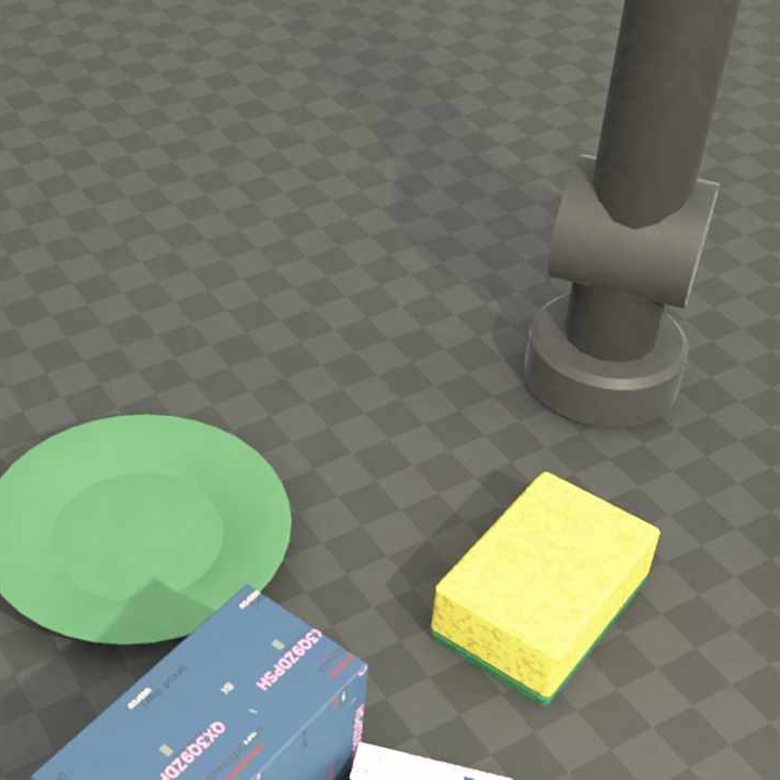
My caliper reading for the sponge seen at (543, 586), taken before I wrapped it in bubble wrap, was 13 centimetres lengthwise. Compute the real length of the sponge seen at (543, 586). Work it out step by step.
Actual span = 13.0 cm (your figure)
No estimate is needed, so the answer is 13.0 cm.
